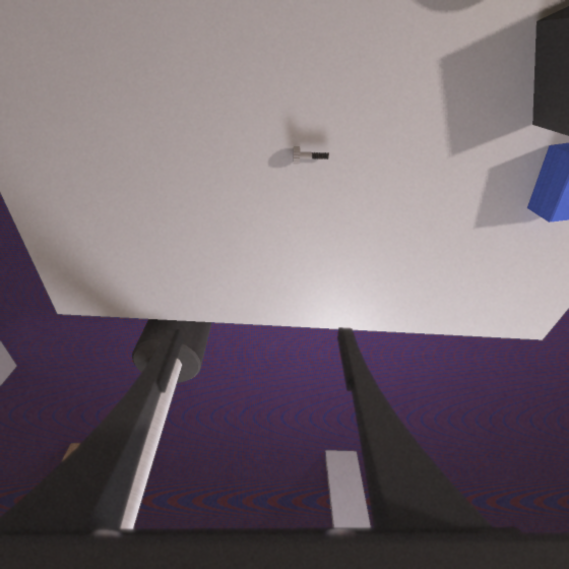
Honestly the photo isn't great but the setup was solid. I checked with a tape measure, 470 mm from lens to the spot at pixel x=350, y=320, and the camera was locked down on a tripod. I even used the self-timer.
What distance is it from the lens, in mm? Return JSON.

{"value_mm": 470}

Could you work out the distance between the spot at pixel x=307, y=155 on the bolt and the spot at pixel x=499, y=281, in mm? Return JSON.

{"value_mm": 318}

